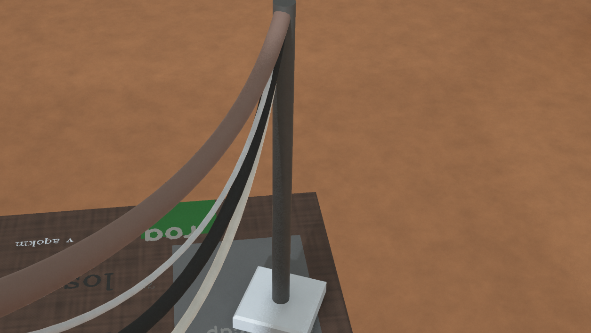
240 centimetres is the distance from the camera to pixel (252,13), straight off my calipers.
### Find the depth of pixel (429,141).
187.5 centimetres.

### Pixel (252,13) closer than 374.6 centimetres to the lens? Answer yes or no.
Yes.

